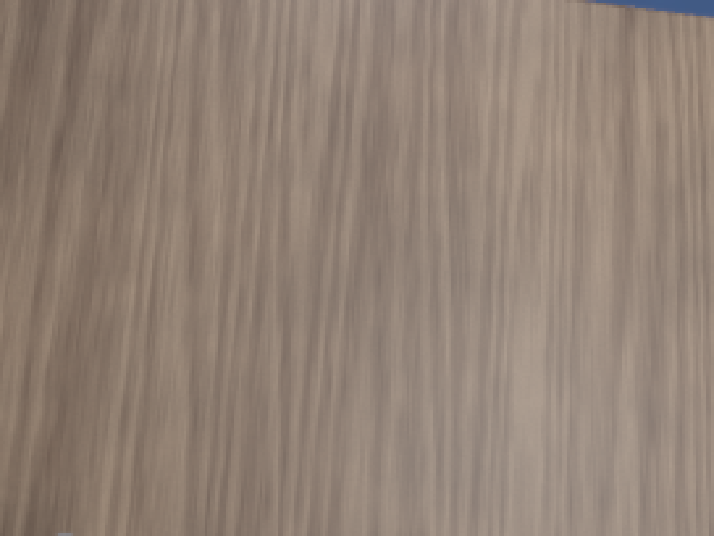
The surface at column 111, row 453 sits 10.1 inches from the camera.
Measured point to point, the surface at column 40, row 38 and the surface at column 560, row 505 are 7.1 inches apart.
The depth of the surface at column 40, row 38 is 11 inches.
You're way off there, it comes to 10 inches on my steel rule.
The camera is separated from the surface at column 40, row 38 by 10 inches.
